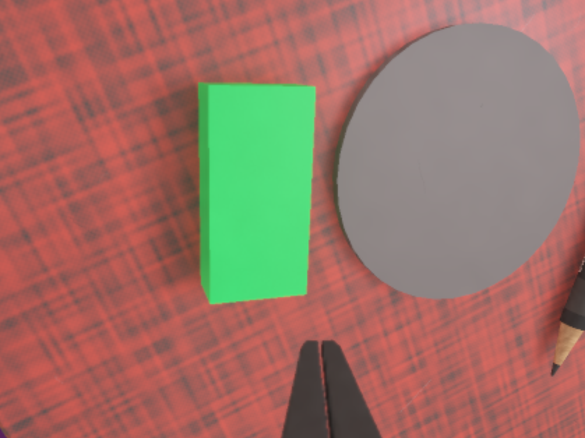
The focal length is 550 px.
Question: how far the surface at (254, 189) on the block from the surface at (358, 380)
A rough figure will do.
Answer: Straight line: 9 centimeters.

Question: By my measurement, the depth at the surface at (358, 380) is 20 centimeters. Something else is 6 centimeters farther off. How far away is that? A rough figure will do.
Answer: It works out to 26 centimeters.

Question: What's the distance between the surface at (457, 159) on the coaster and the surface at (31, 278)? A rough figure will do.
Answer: It comes to 14 centimeters.

